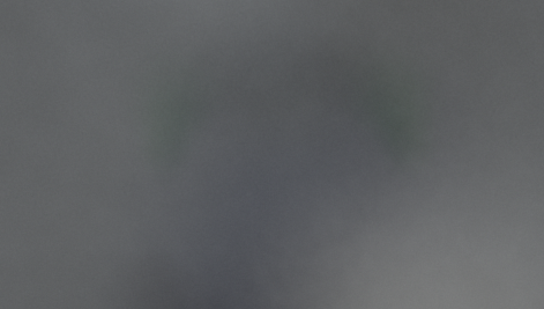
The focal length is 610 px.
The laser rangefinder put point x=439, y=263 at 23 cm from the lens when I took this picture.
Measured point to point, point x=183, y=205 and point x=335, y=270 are 6.3 cm apart.
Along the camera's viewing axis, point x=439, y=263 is 23 cm out.
